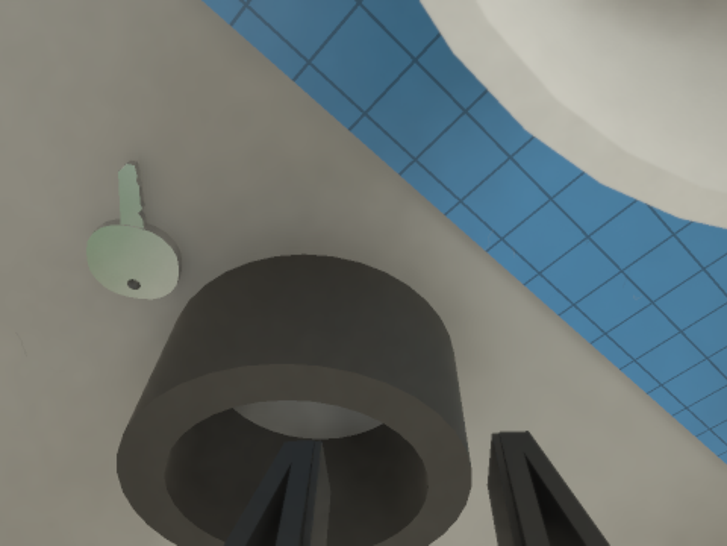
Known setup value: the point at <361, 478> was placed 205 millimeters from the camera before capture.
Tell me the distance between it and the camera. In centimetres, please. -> 20.5
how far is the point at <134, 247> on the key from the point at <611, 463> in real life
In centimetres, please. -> 20.4
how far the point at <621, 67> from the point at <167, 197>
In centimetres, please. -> 13.5
